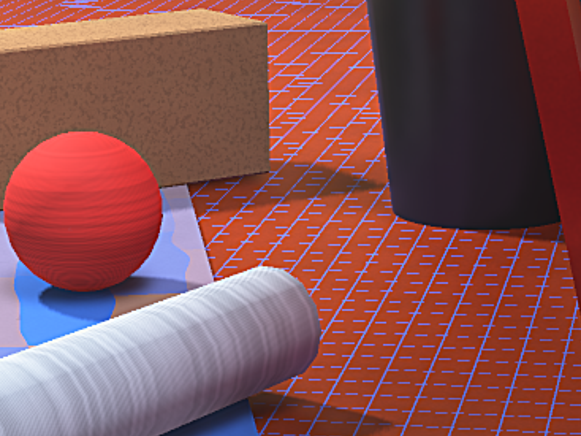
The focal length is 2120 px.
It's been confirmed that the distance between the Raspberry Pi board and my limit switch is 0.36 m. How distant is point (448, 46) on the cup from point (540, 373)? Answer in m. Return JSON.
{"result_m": 0.14}
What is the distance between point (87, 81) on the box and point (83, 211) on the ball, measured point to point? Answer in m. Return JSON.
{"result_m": 0.125}
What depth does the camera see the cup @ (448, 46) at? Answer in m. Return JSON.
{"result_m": 0.58}
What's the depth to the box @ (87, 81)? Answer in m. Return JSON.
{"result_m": 0.627}
